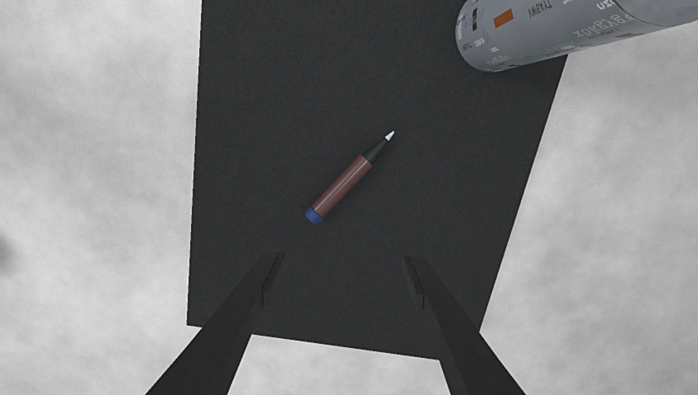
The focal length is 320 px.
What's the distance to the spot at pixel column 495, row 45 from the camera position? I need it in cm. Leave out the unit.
17
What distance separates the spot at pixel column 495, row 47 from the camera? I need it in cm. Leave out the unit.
17
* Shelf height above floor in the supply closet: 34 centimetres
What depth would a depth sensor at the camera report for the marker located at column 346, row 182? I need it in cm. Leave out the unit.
23
